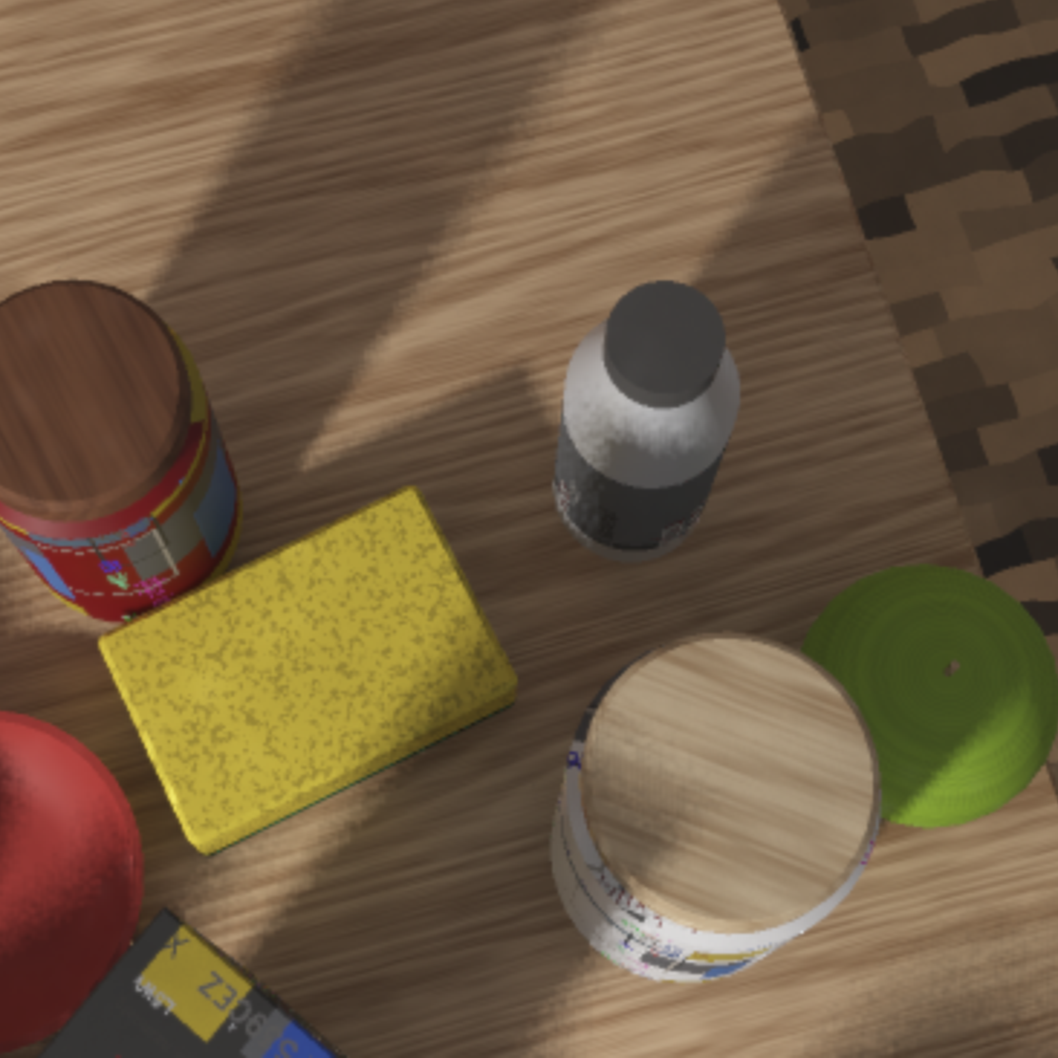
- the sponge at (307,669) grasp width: 7.1 centimetres
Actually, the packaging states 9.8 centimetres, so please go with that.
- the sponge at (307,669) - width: 9.8 centimetres
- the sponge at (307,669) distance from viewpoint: 96.1 centimetres
